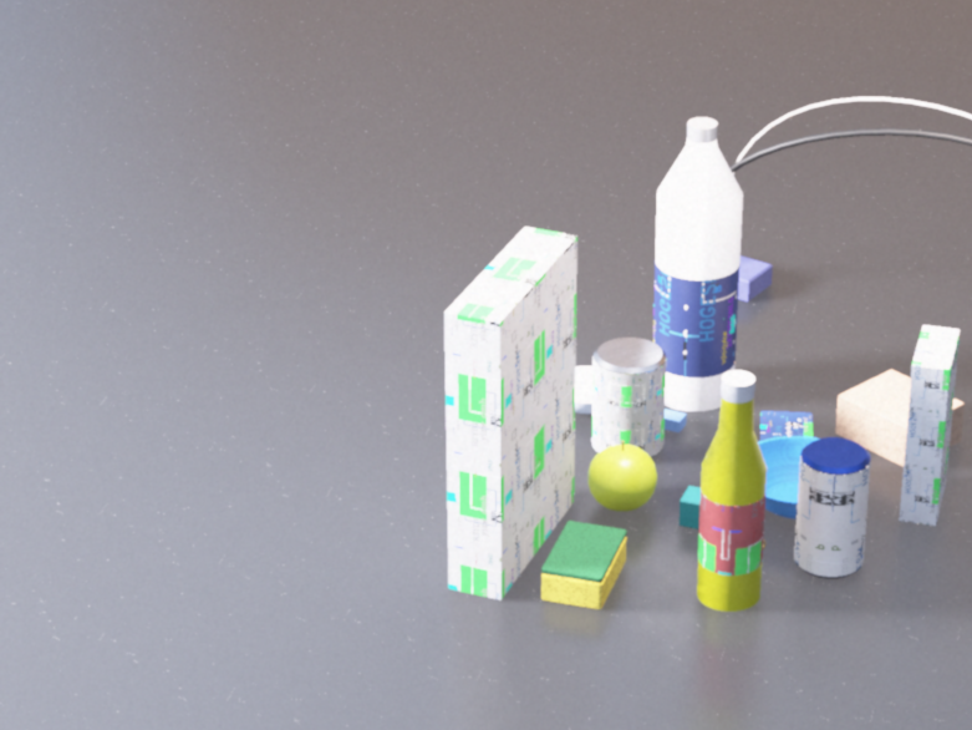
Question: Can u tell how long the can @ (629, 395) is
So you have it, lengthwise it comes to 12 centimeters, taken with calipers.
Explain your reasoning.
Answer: Actual size = 12.0 cm (your figure)
No estimate is needed, so the answer is 12.0 cm.
